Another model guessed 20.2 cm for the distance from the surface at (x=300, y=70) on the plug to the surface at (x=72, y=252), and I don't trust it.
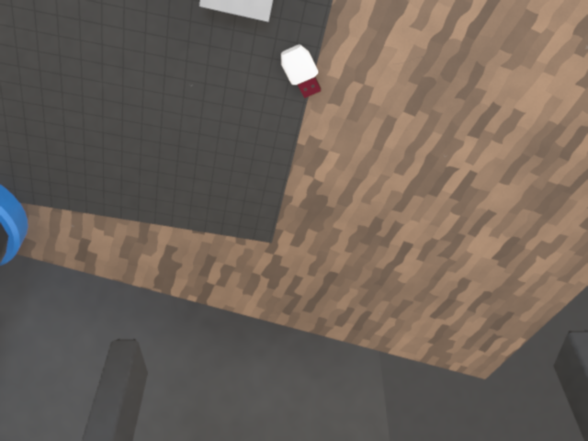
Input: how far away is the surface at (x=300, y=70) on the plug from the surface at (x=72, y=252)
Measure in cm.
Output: 25.2 cm
